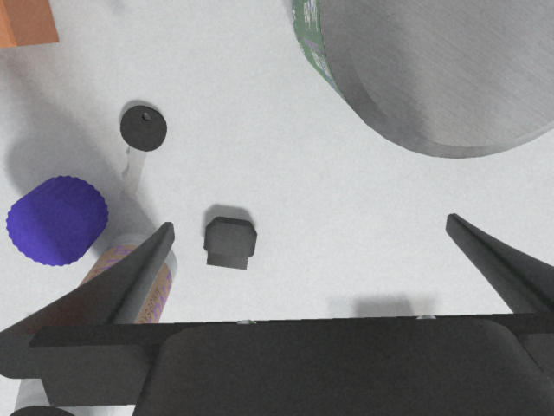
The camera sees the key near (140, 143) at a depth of 20.8 cm.
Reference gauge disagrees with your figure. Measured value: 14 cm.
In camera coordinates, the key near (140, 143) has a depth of 14 cm.
